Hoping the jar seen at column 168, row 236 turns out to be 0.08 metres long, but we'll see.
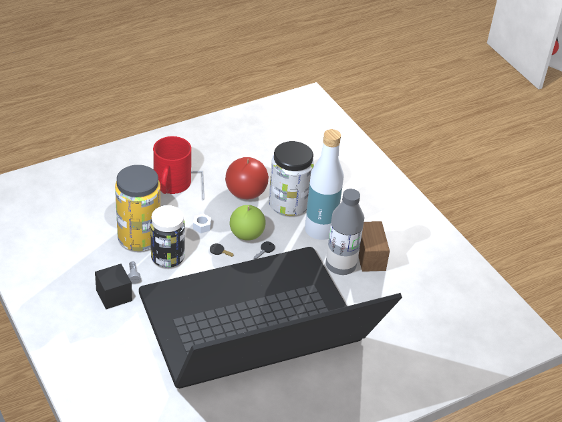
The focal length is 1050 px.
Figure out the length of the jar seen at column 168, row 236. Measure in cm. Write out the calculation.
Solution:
Depth ≈ 188.4 cm
Edge pixels: (167, 205), (167, 267)
Size in the image = 267 - 205 = 62 px
Actual size = depth * size in the image / focal length = 188.4 * 62 / 1050 = 11.1 cm
